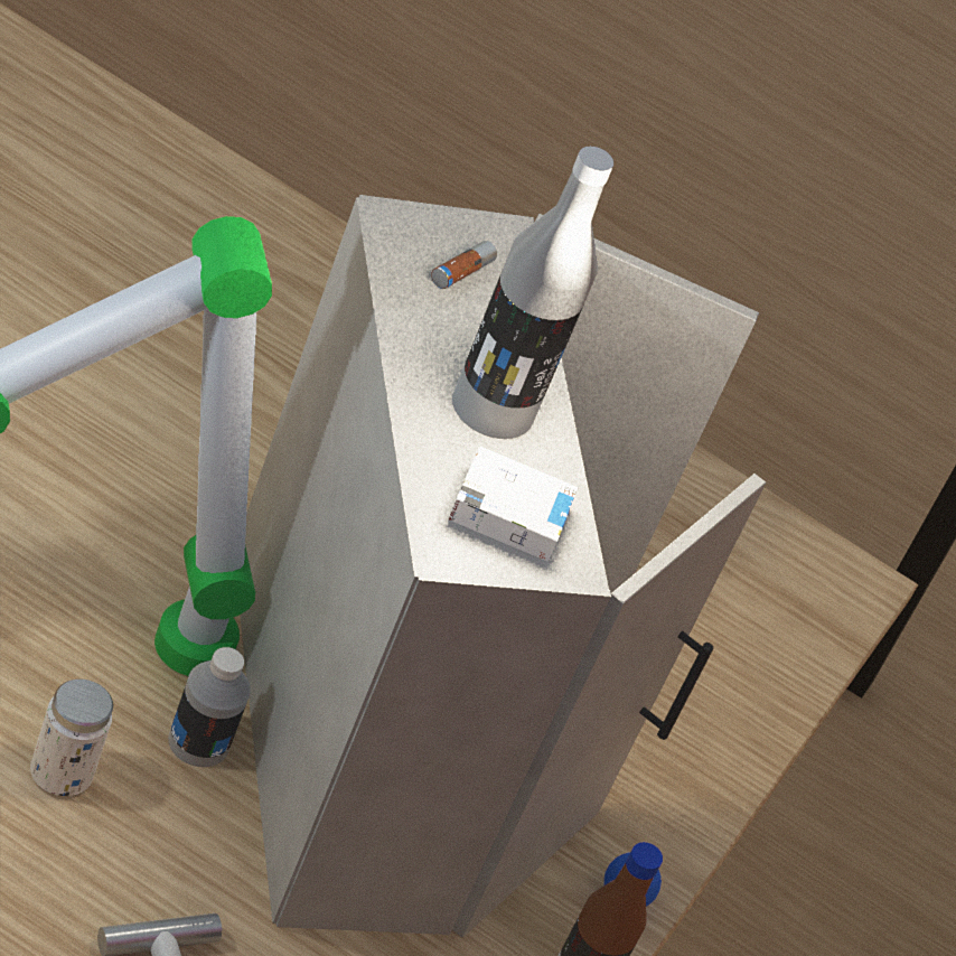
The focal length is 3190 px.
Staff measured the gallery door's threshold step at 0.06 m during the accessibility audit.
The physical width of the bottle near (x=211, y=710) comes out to 0.06 m.
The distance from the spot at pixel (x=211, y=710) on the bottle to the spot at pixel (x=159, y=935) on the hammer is 0.23 m.
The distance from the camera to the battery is 2.92 m.
